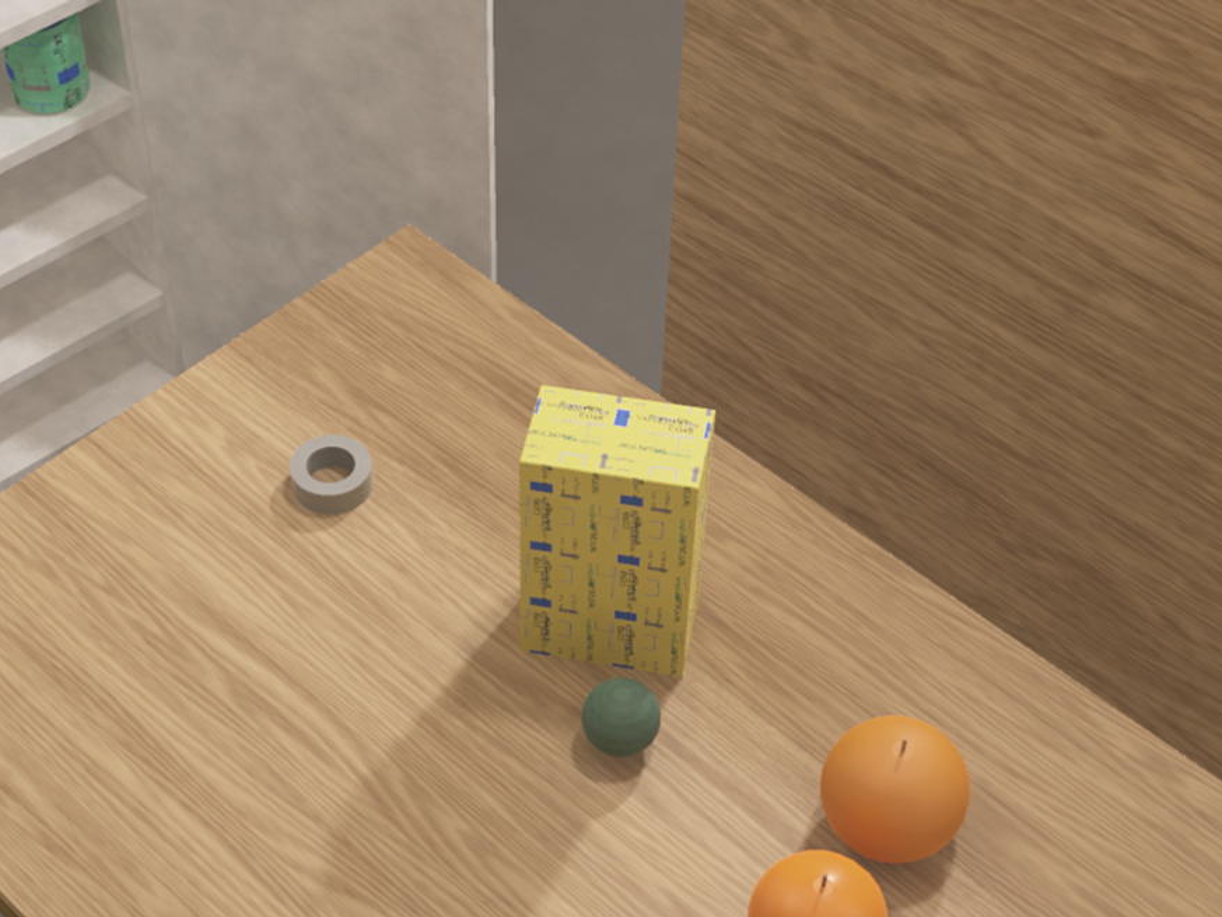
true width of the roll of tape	0.05 metres
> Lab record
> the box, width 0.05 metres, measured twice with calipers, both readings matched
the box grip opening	0.05 metres
